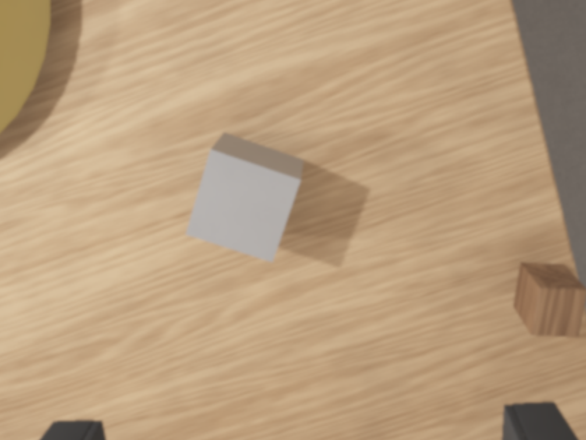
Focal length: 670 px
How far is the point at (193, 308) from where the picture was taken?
about 488 mm
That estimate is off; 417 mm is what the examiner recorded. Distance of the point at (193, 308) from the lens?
417 mm
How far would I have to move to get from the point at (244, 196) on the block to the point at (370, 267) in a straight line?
about 101 mm
